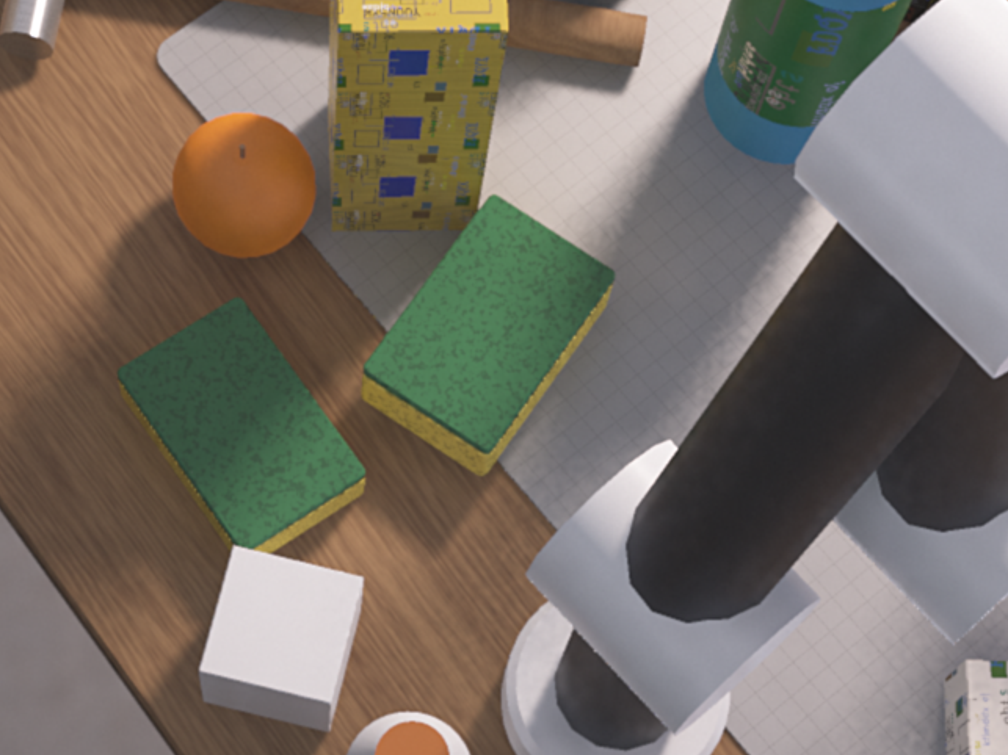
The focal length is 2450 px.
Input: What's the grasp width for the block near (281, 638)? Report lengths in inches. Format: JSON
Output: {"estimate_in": 2.3}
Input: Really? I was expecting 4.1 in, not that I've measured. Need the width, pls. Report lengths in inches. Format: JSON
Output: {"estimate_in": 2.3}
